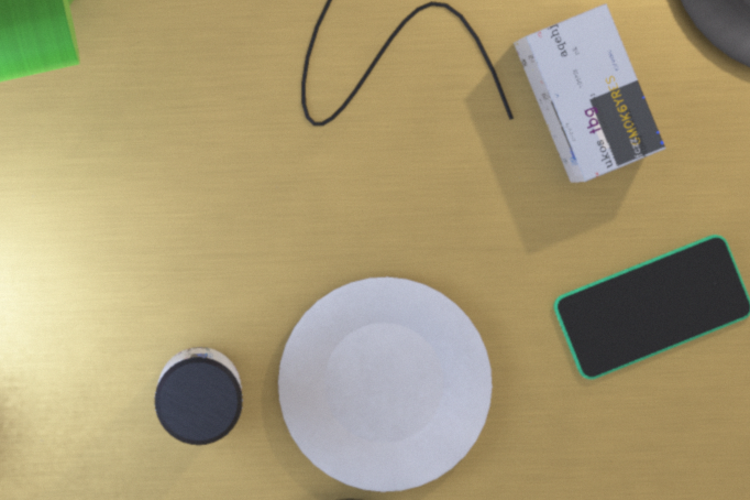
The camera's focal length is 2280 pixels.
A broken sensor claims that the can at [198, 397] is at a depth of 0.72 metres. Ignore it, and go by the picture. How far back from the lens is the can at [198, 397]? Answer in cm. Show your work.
Physical span ≈ 6.4 cm
Opposite edges: (155, 395), (241, 395)
Span in the image = 241 - 155 = 86 px
Depth = focal length × physical span / span in the image = 2280 × 6.4 / 86 = 169.7 cm
